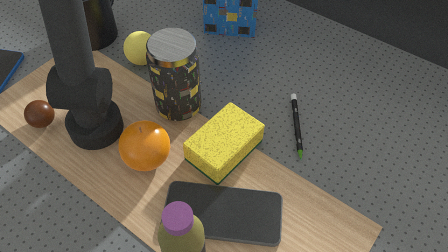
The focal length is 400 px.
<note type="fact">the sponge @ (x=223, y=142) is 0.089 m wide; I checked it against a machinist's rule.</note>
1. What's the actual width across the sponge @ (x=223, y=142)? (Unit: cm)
8.9 centimetres
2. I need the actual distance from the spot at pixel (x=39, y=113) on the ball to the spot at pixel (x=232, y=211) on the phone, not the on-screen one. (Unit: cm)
37.6 centimetres
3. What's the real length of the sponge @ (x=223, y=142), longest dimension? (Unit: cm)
13 centimetres
